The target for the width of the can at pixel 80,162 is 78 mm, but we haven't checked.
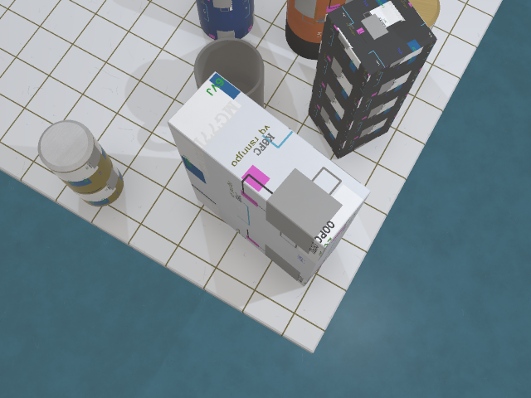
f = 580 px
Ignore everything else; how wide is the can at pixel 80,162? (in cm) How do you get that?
Depth: about 57.3 cm
Opposite edges: (63, 182), (100, 145)
Apparent size = sqrt((100 - 63)^2 + (182 - 145)^2) = 52 px
True size = depth * apparent size / focal length = 57.3 * 52 / 580 = 5.1 cm
